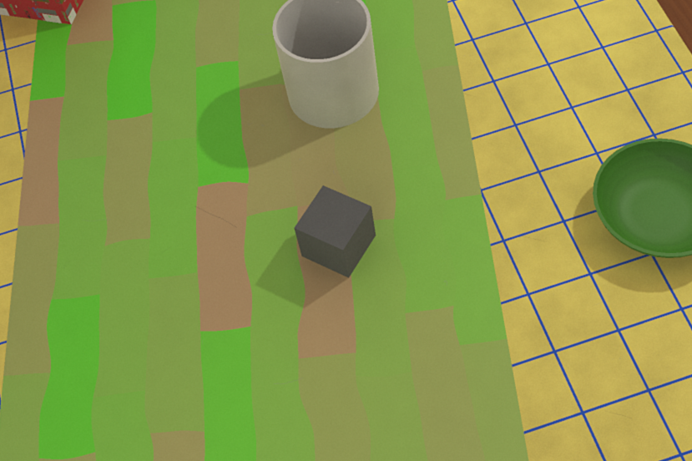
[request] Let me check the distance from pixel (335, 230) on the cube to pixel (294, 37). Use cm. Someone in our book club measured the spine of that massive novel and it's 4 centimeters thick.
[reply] 20 centimeters
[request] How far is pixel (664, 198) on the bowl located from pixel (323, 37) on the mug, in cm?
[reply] 33 centimeters
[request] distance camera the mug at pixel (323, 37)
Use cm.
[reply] 97 centimeters
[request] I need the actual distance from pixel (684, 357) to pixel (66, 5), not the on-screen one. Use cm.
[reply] 64 centimeters
